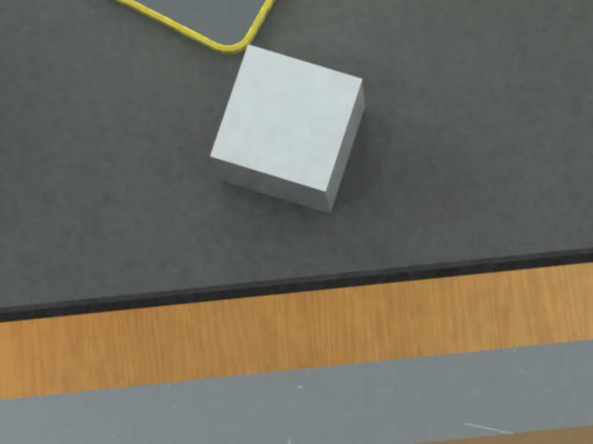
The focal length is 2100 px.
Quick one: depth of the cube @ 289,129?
The camera sees the cube @ 289,129 at a depth of 824 millimetres.
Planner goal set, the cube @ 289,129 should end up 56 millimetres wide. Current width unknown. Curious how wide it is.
In reality, the cube @ 289,129 is 55 millimetres wide.
